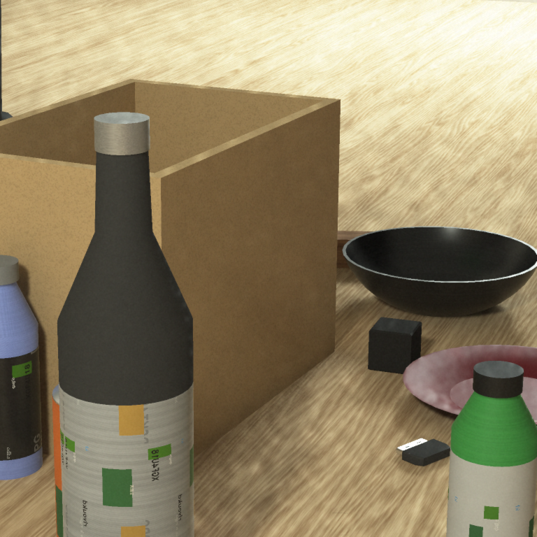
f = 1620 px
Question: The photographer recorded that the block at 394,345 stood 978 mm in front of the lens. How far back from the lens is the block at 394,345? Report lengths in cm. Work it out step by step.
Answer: Depth ≈ 97.8 cm (your figure)
Answer: 97.8 cm
